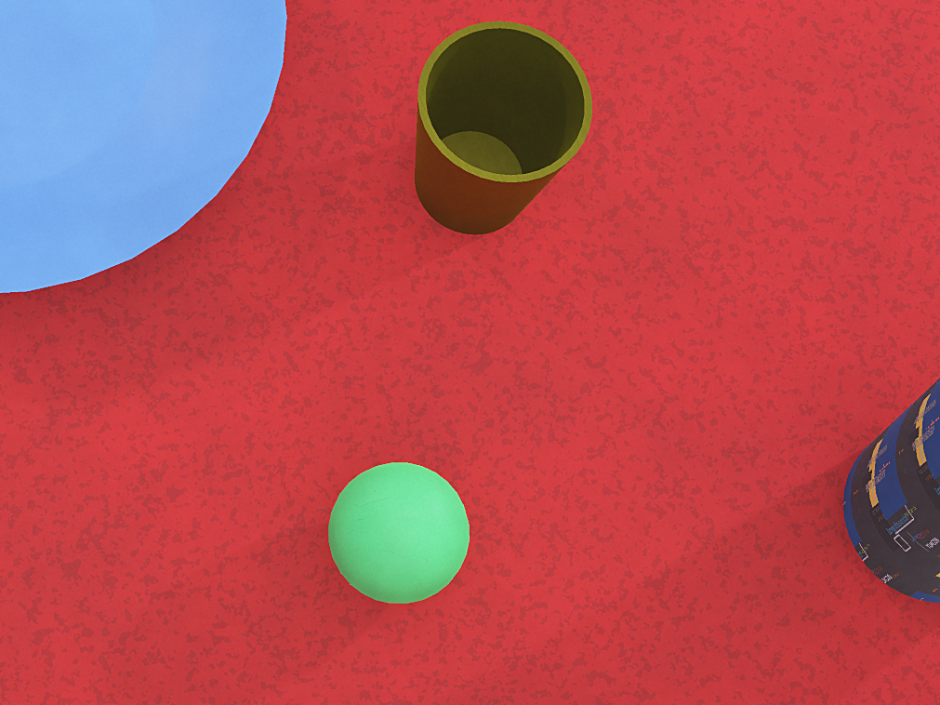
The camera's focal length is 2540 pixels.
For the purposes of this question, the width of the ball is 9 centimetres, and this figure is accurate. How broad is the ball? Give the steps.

Actual size = 9.0 cm, as given
No estimate is needed, so the answer is 9.0 cm.
